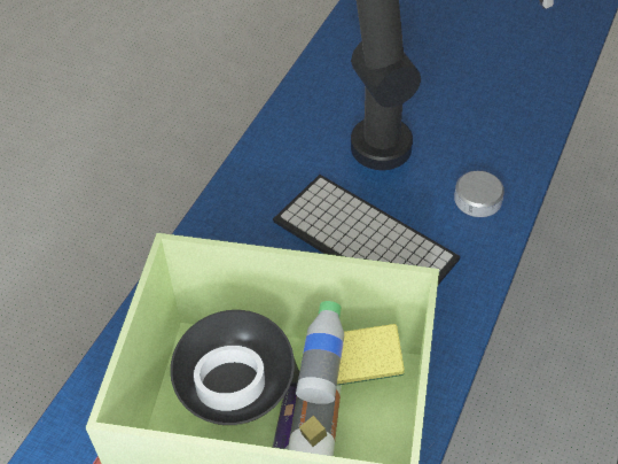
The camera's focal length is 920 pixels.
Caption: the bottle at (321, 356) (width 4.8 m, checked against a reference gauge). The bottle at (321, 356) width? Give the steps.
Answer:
4.8 m can't be right, so I'll go by the picture.
Depth ≈ 119.7 cm
Edges: (304, 349), (341, 355)
Apparent size = √((341 - 304)² + (355 - 349)²) = 37 px
Actual size = depth · apparent size / focal length = 119.7 · 37 / 920 = 4.8 cm
